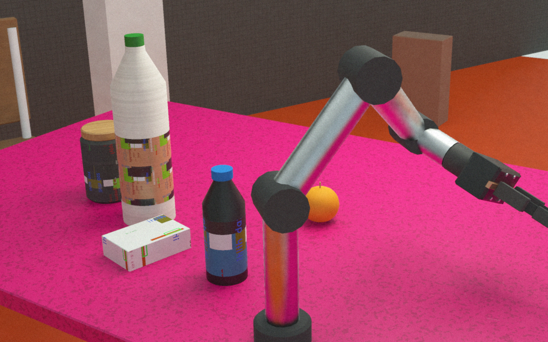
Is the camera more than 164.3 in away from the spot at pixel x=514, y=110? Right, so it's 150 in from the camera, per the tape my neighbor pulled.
no
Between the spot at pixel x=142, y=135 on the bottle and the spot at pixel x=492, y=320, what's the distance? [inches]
20.7
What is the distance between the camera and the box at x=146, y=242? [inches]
41.4
